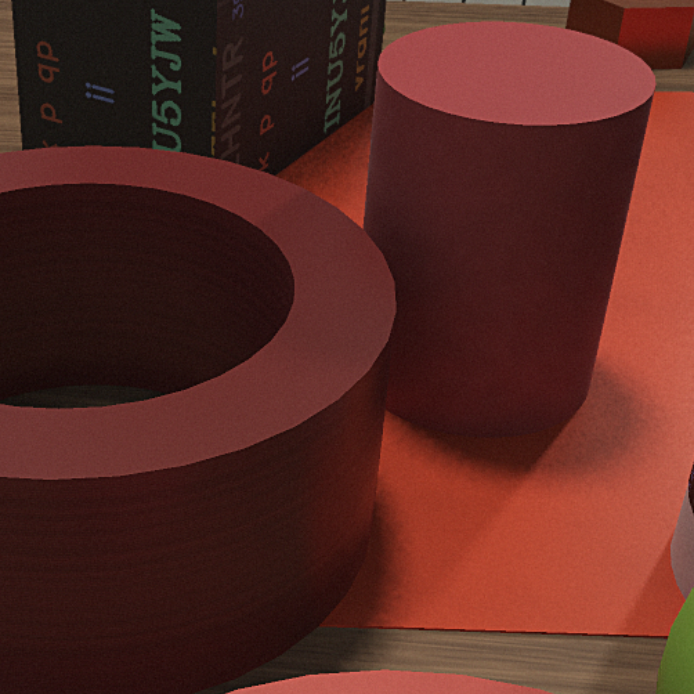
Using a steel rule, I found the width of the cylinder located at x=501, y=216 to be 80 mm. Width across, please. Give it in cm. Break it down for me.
Physical span = 8.0 cm, as given
Answer: 8.0 cm
